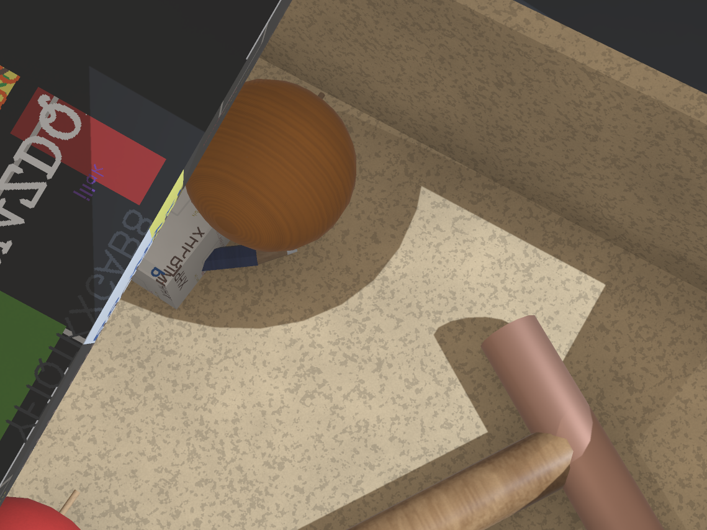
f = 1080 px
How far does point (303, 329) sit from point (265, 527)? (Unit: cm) 8.6 centimeters
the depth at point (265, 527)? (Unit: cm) 44.4 centimeters
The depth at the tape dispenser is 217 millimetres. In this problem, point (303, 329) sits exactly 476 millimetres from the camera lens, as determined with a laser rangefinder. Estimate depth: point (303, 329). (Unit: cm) 47.6 centimeters
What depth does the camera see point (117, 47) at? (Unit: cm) 33.9 centimeters
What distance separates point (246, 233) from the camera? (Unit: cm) 42.6 centimeters
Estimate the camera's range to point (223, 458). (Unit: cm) 45.5 centimeters
